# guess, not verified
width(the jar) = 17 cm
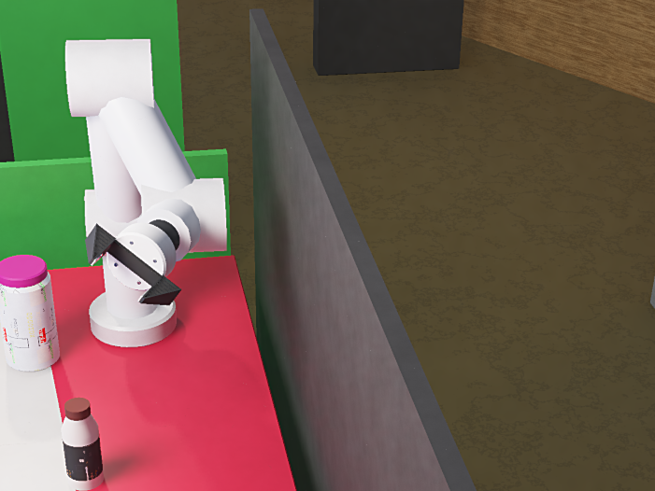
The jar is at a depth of 172 cm.
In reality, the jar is 7 cm wide.
